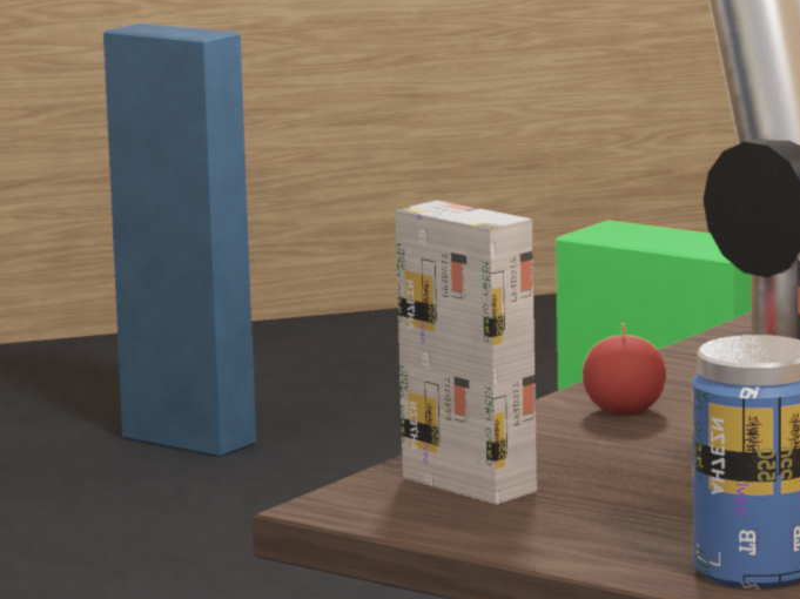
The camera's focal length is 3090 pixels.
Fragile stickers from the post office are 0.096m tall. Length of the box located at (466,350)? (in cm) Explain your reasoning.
Distance ≈ 205.9 cm
Opposite edges: (463, 206), (470, 497)
Apparent size = √((470 - 463)² + (497 - 206)²) = 291 px
Physical size = distance · apparent size / focal length = 205.9 · 291 / 3090 = 19.4 cm
